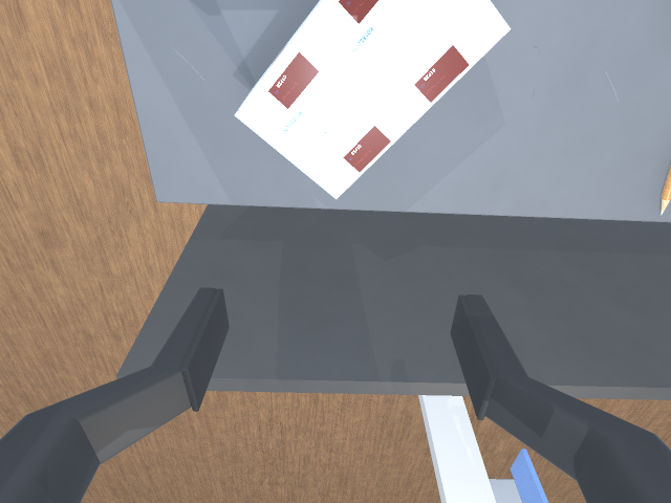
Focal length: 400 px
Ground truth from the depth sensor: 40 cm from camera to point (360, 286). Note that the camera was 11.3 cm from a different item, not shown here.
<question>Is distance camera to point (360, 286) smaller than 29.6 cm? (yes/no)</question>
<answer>No.</answer>
